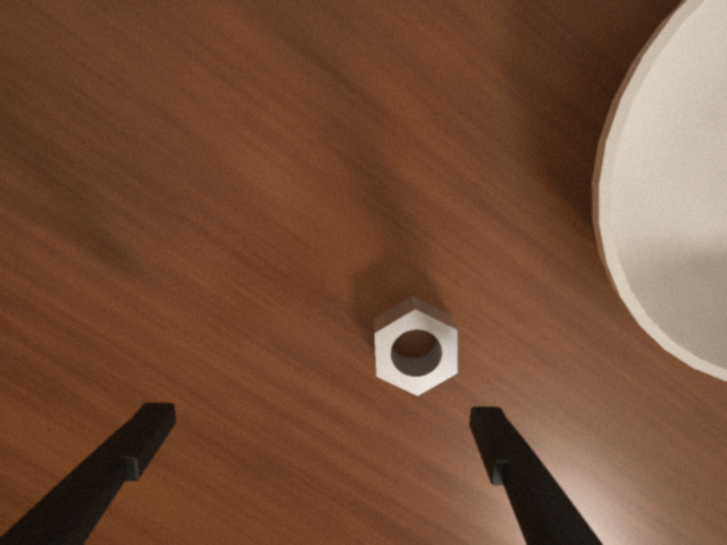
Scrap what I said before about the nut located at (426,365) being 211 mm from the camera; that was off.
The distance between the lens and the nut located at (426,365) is 163 mm.
